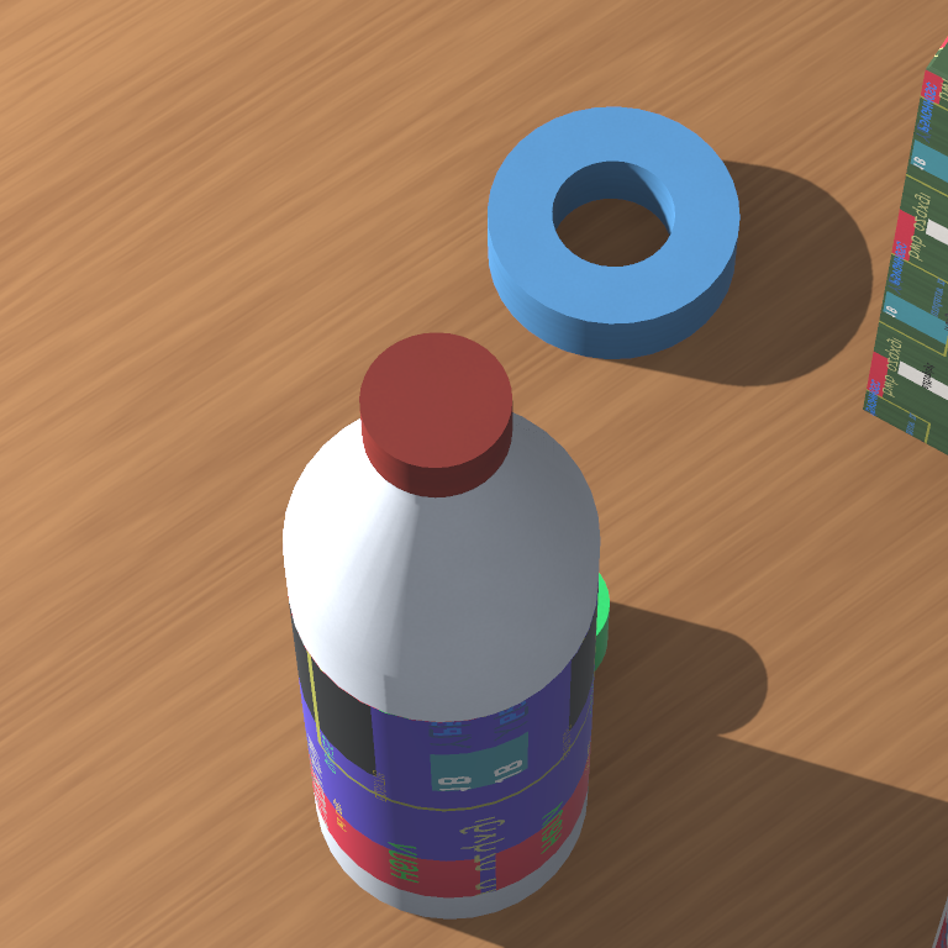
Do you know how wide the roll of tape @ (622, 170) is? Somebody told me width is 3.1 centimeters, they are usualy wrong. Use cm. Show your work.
Depth ≈ 94.4 cm
Edges: (488, 232), (737, 232)
Apparent size = 737 - 488 = 249 px
Focal length ≈ 3640 px
Real size = depth * apparent size / focal length = 94.4 * 249 / 3640 = 6.5 cm
